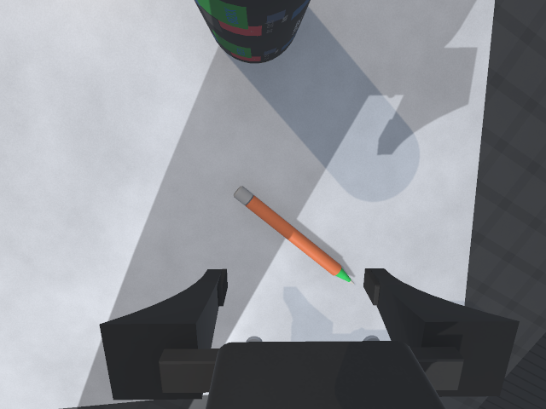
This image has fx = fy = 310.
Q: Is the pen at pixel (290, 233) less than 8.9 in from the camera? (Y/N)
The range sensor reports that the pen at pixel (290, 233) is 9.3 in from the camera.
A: N.
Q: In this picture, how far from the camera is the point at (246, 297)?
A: The depth is 10.2 in.
